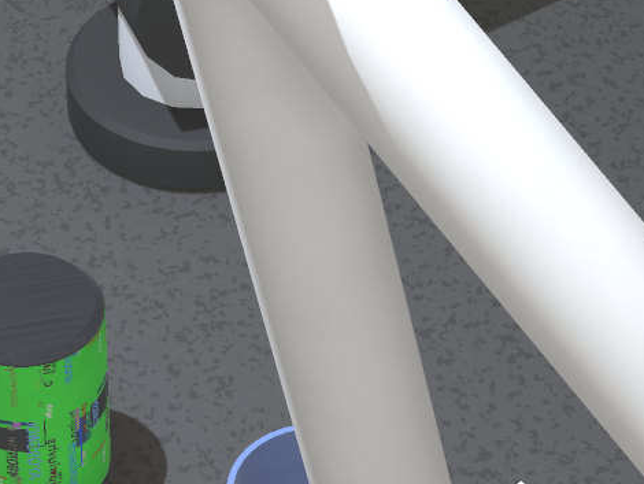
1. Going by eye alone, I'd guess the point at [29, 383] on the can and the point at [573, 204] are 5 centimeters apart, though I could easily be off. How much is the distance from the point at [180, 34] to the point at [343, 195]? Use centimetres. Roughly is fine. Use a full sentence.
A string stretched from the point at [180, 34] to the point at [343, 195] would measure 58 centimeters.
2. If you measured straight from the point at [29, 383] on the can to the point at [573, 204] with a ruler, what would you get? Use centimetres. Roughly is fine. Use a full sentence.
Measured point to point, the point at [29, 383] on the can and the point at [573, 204] are 55 centimeters apart.
